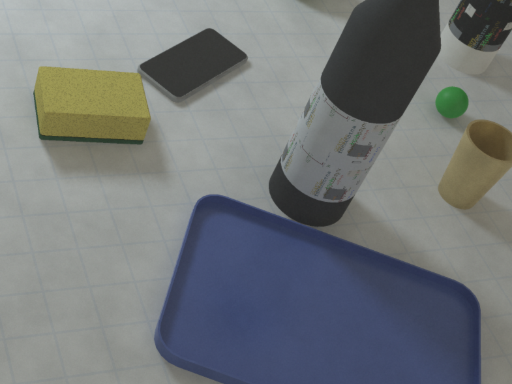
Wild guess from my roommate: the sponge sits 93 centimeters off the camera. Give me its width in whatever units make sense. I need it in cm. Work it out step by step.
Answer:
Distance: about 102.4 cm
Edges: (90, 142), (93, 70)
Span in pixels = sqrt((93 - 90)^2 + (142 - 70)^2) = 72 px
Focal length: about 960 px
Actual span = distance * span in pixels / focal length = 102.4 * 72 / 960 = 7.7 cm
